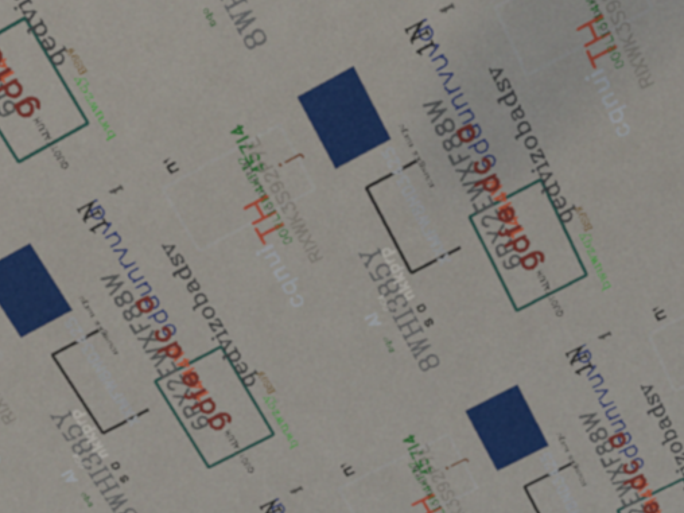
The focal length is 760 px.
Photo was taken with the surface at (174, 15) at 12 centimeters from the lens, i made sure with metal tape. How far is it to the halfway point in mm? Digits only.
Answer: 60
